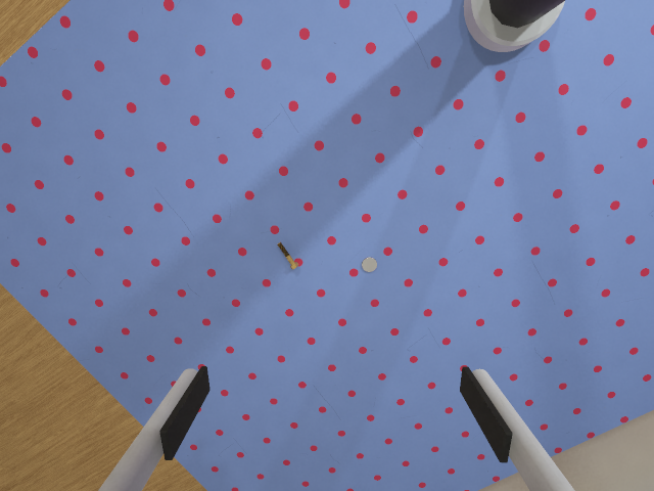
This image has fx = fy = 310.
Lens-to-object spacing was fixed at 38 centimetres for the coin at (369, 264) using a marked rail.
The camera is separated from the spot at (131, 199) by 36.6 centimetres.
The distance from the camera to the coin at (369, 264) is 38 centimetres.
